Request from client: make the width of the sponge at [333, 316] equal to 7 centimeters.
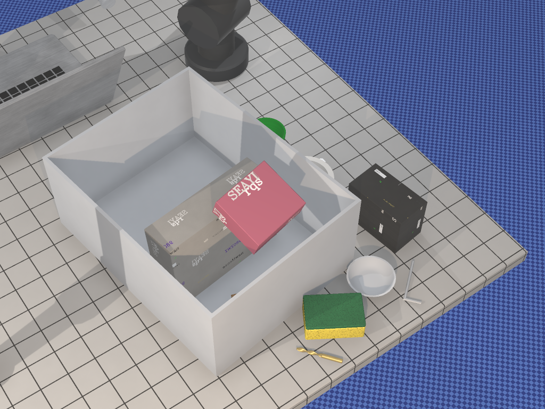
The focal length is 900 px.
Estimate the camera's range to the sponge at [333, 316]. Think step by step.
Physical size: about 6.7 cm
Edges: (333, 294), (335, 337)
Apparent size = sqrt((335 - 333)^2 + (337 - 294)^2) = 43 px
Depth = focal length * physical size / apparent size = 900 * 6.7 / 43 = 140.2 cm
